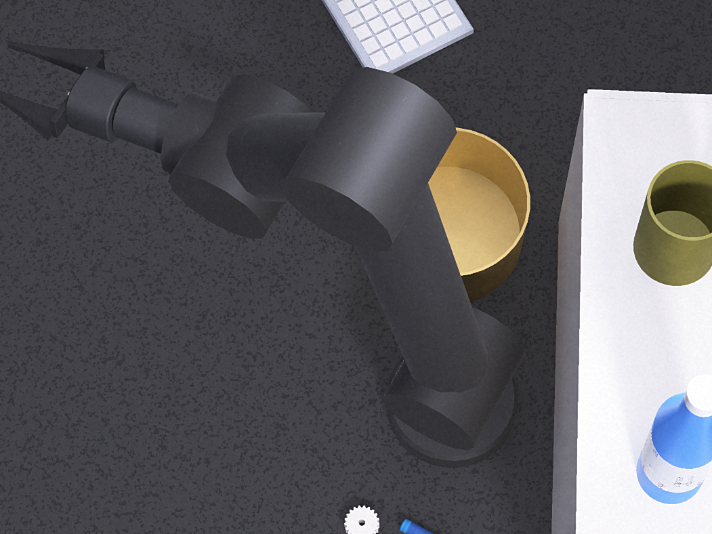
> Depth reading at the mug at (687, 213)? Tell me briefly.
Approximately 2.01 m.
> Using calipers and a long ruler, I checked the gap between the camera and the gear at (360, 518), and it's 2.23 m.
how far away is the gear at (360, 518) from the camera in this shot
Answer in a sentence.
The answer is 2.23 m.
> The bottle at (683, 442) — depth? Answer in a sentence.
It's 1.77 m away.
